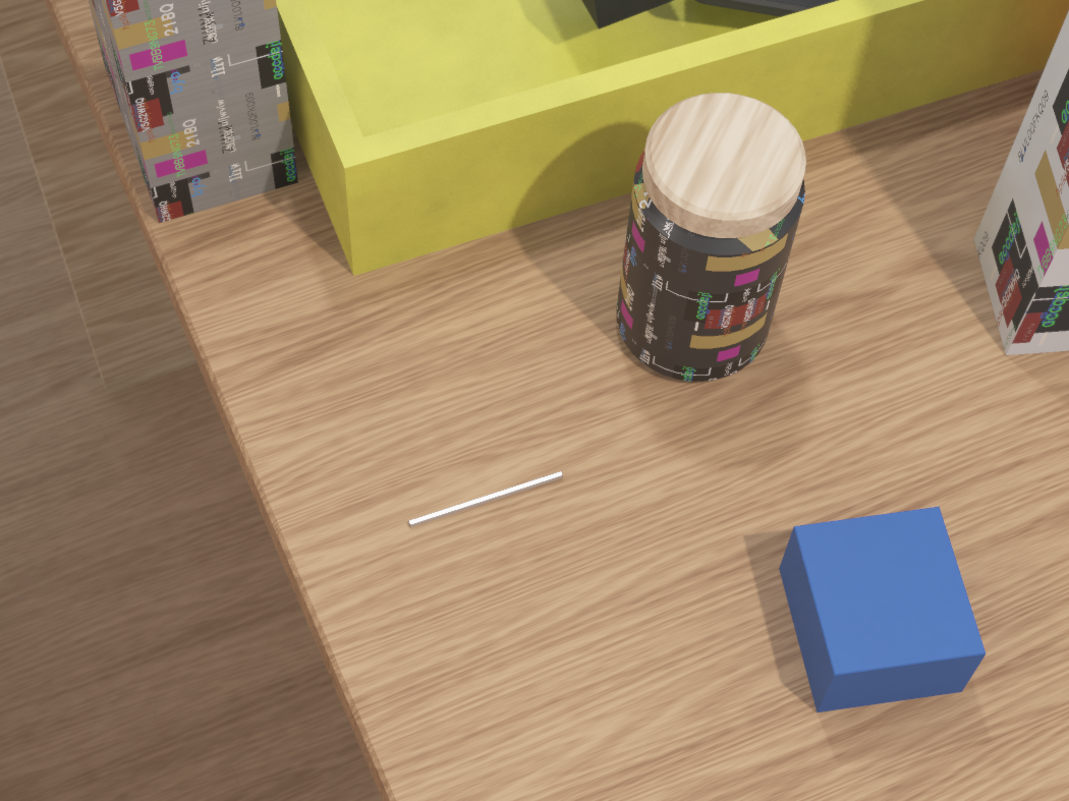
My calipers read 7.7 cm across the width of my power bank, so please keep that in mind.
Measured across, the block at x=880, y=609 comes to 6.4 cm.
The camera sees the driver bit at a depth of 73.5 cm.
